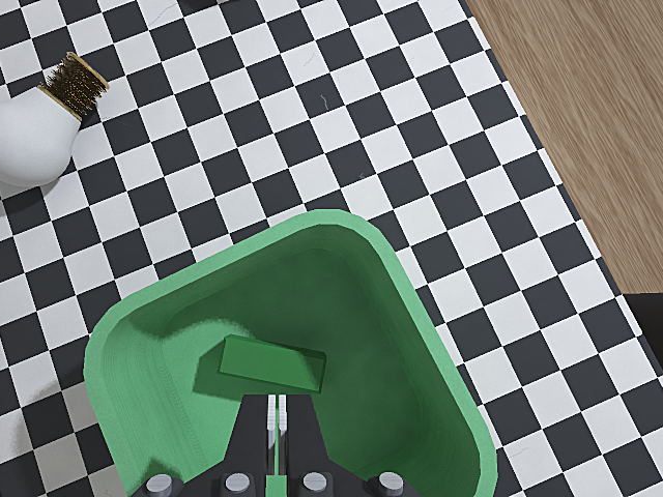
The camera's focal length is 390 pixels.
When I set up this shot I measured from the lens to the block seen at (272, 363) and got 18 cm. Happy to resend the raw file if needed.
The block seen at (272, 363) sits 18 cm from the camera.
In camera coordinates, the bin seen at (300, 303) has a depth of 20.6 cm.
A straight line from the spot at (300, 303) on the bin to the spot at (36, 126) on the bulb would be 15.8 cm long.
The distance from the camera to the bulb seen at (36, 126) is 17.2 cm.
